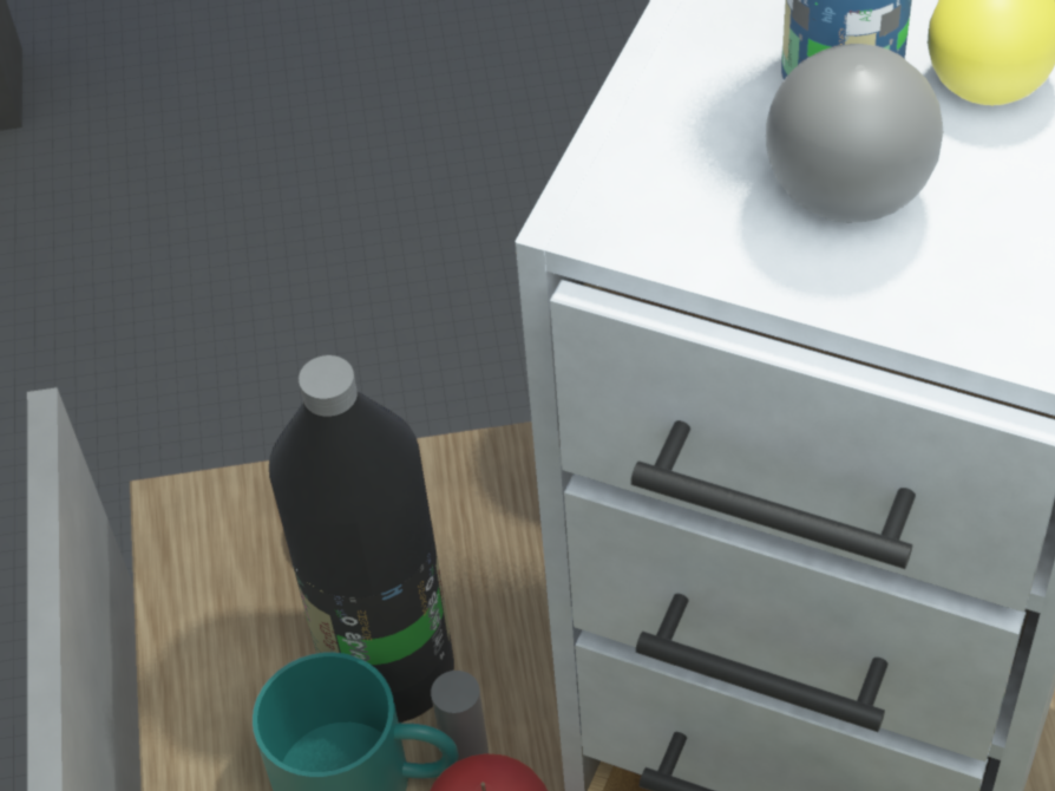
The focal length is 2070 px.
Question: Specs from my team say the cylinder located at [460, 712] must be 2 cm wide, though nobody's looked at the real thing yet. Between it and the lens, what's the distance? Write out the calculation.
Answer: Actual span ≈ 2.9 cm
Opposite edges: (435, 719), (482, 711)
Span in pixels = √((482 − 435)² + (719 − 711)²) = 48 px
Depth = focal length × actual span ÷ span in pixels = 2070 × 2.9 ÷ 48 = 125.1 cm
